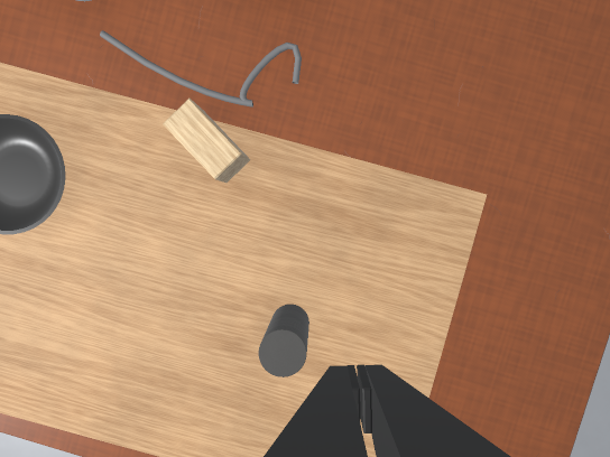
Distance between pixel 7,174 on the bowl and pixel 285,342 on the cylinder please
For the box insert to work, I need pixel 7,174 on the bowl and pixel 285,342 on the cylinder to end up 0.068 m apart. Estimated: 0.266 m.
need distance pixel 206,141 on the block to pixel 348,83 They're about 0.123 m apart.
